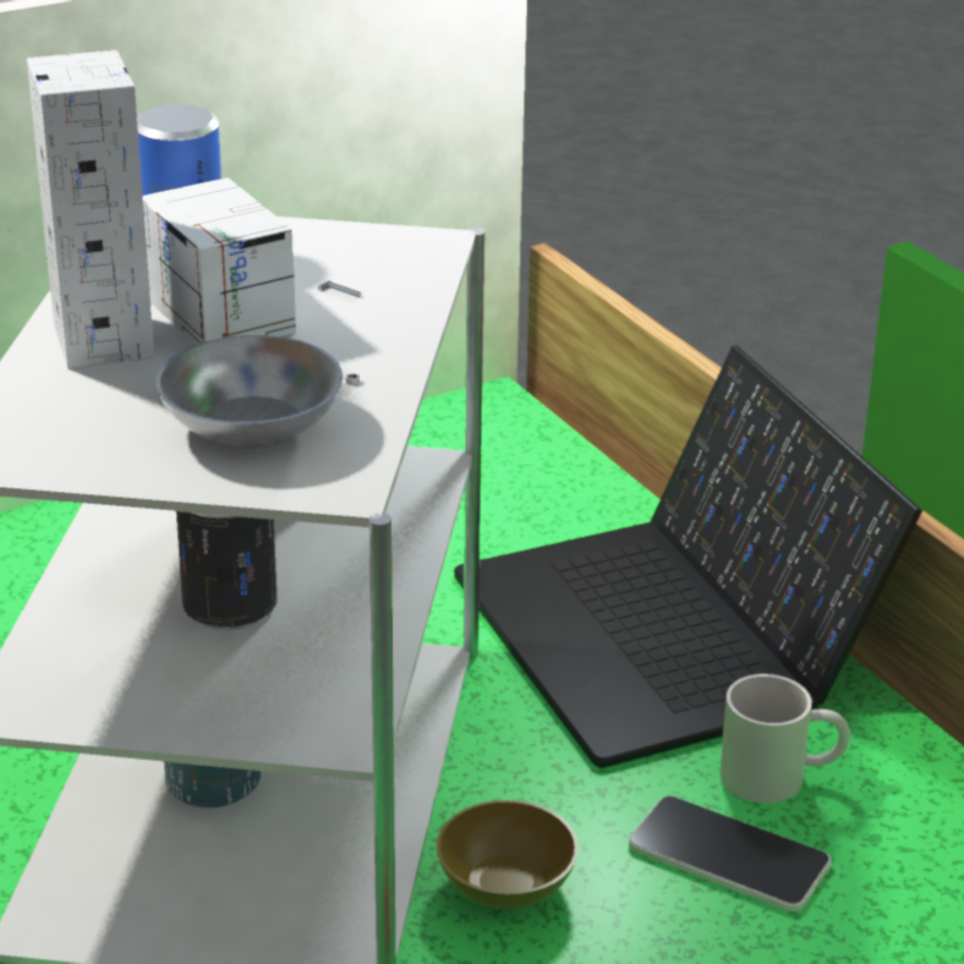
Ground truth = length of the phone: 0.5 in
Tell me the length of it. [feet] About 0.5ft, going by the photo. Is 0.5 in a typo?
